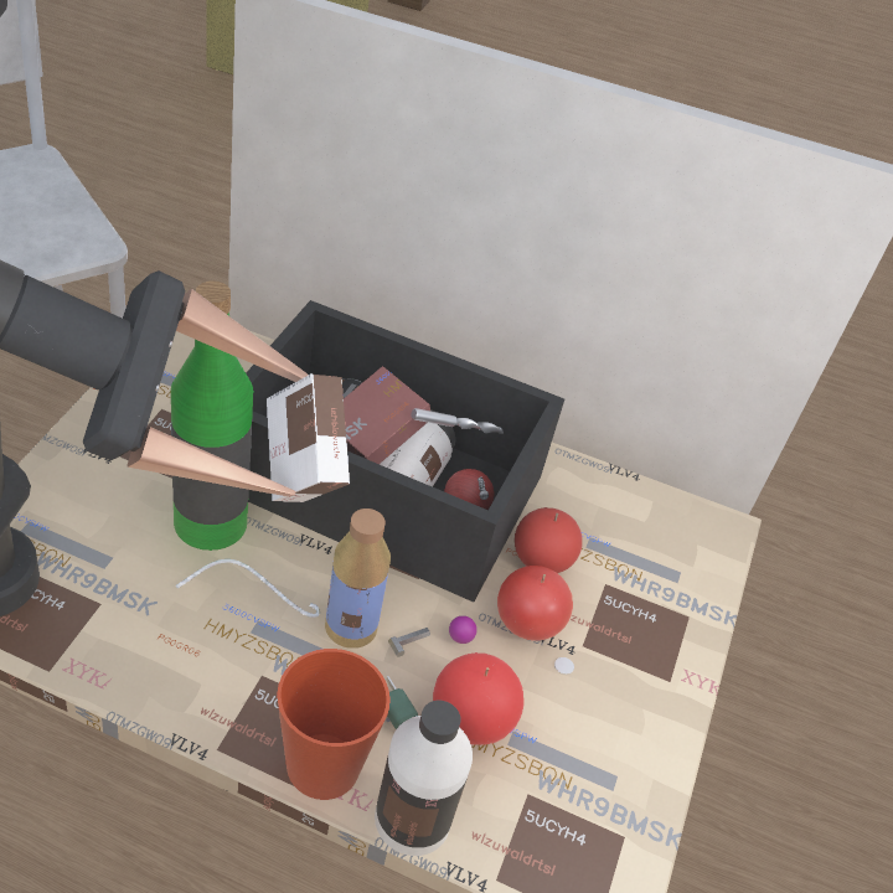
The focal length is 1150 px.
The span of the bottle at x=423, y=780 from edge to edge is 2.4 inches.
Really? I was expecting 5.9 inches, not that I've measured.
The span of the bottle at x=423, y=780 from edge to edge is 2.4 inches.
